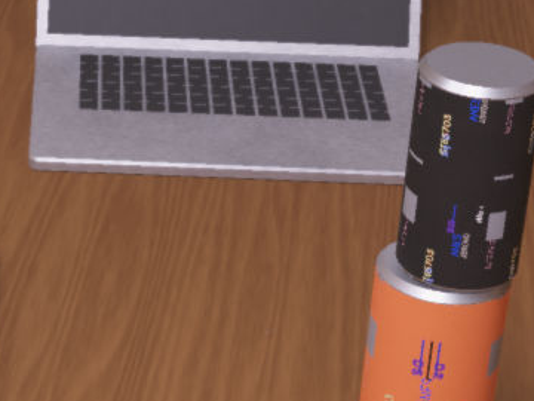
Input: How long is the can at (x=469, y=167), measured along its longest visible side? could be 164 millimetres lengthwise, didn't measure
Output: 133 millimetres
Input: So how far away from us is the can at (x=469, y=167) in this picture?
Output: 1127 millimetres
